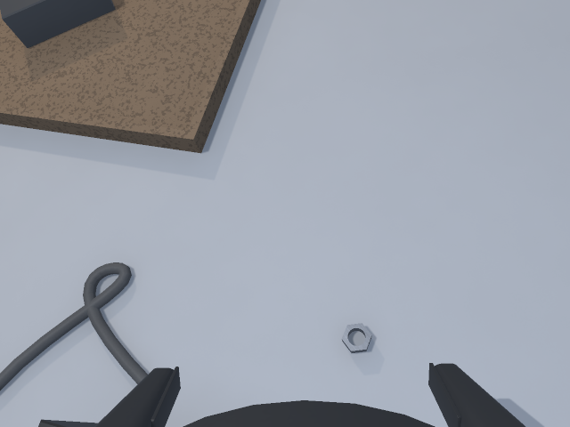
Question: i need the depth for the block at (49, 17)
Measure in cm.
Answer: Looks like 35.4 centimeters.

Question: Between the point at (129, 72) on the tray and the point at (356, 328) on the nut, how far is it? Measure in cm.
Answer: I get 24.4 centimeters.

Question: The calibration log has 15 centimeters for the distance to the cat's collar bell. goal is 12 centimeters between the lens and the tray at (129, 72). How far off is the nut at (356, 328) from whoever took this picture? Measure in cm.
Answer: The camera is 23 centimeters from the nut at (356, 328).

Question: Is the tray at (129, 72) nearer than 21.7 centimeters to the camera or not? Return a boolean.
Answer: false

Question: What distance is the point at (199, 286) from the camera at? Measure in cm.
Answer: About 25.8 centimeters from the camera.

